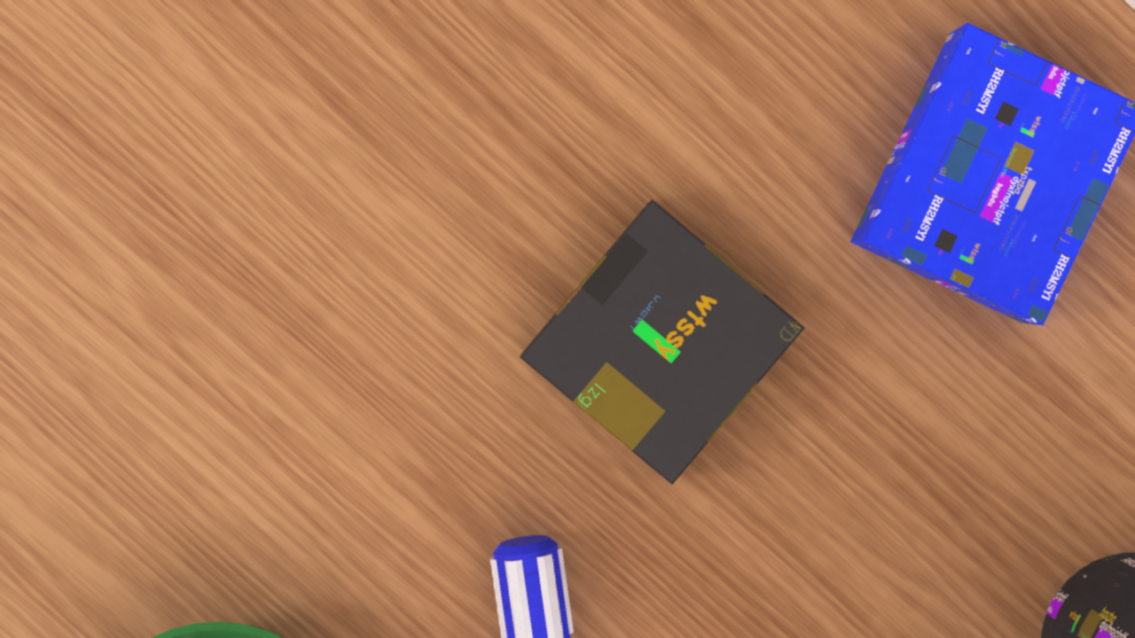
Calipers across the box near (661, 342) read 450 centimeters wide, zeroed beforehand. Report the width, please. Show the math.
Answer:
450 centimeters can't be right, so I'll go by the picture.
Distance from the camera ≈ 56.0 cm
Edges: (585, 278), (738, 406)
Apparent span = √((738 - 585)² + (406 - 278)²) = 199 px
Focal length ≈ 1460 px
Physical span = distance from the camera · apparent span / focal length = 56.0 · 199 / 1460 = 7.6 cm
